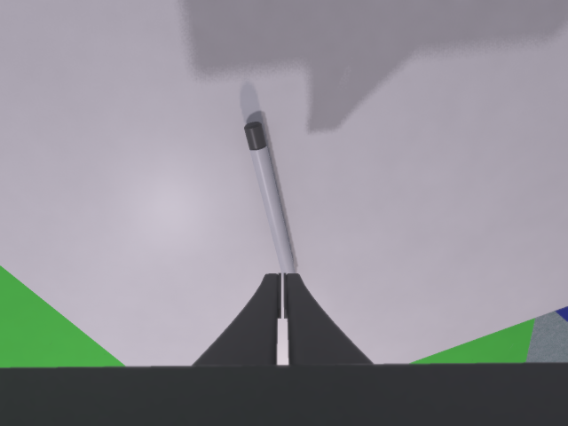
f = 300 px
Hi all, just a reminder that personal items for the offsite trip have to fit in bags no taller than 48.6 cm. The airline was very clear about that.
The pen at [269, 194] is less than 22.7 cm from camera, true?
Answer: Yep
